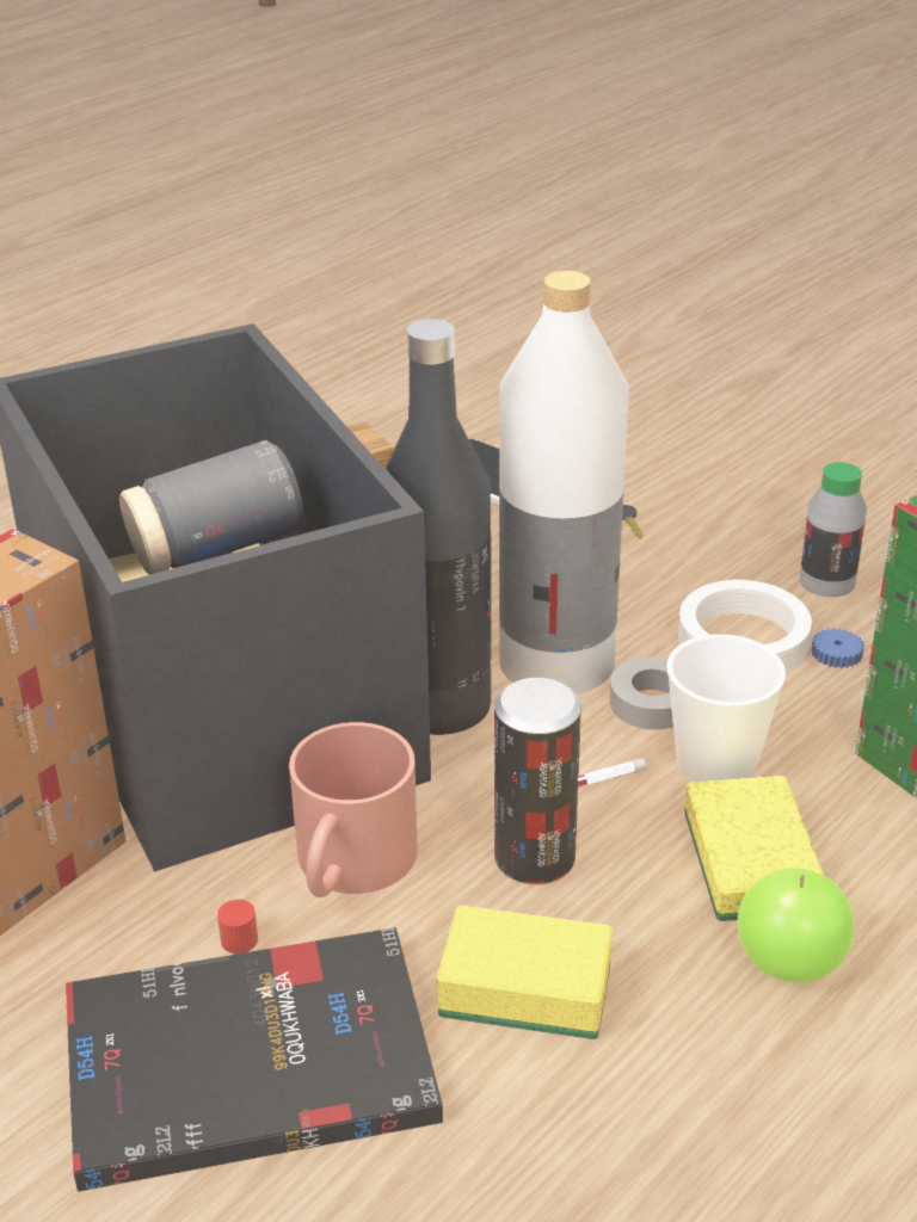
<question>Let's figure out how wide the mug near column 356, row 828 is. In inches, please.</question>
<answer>3 inches</answer>
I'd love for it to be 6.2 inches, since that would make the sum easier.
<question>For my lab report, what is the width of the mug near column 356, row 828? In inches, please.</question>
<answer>3 inches</answer>
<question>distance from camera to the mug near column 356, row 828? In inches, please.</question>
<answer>41.5 inches</answer>
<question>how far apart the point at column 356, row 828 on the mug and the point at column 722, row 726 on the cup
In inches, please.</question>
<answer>10 inches</answer>
